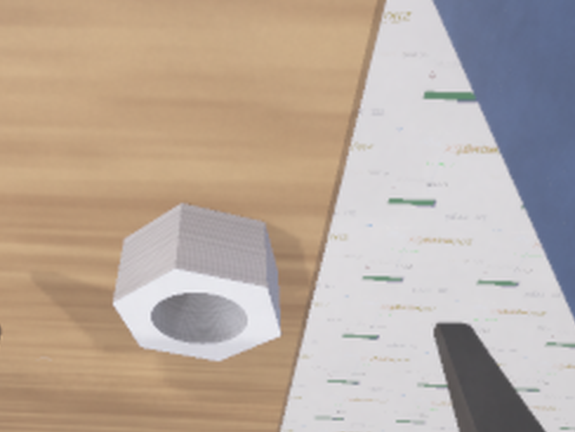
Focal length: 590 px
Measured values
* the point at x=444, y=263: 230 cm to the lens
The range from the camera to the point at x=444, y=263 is 230 cm.
